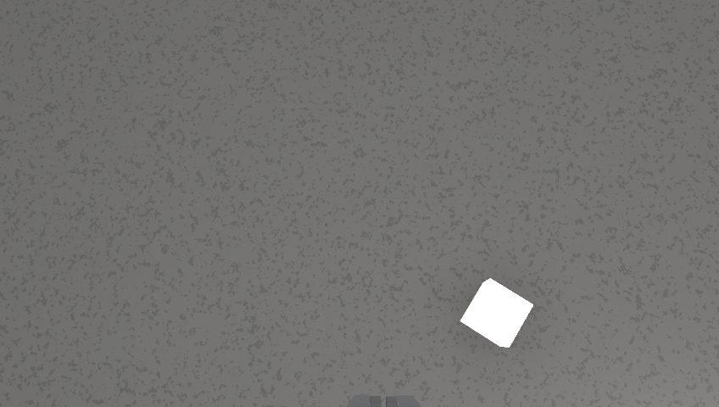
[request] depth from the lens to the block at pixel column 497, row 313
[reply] roughly 13 inches
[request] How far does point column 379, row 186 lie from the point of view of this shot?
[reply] roughly 15.1 inches
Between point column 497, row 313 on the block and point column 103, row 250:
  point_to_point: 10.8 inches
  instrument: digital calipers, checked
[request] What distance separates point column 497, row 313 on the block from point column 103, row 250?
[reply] 10.8 inches
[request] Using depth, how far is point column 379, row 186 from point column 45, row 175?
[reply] roughly 9.8 inches
